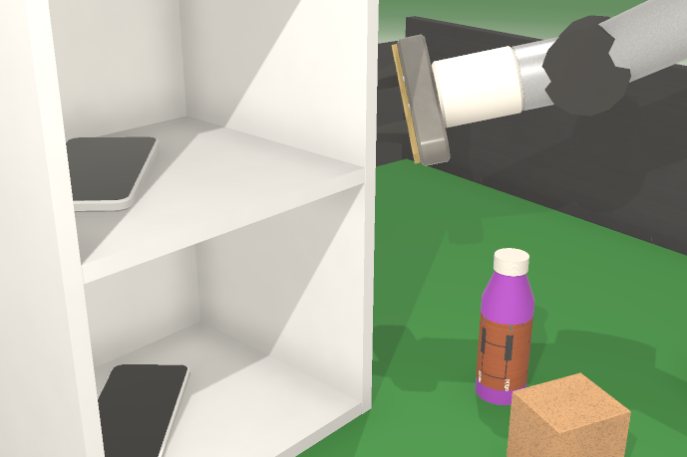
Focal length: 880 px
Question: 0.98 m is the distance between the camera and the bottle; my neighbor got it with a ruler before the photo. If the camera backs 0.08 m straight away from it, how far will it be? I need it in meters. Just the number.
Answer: 1.06

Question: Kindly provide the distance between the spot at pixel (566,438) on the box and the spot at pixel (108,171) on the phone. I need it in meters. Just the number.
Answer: 0.5

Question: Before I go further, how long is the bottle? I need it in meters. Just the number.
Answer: 0.186

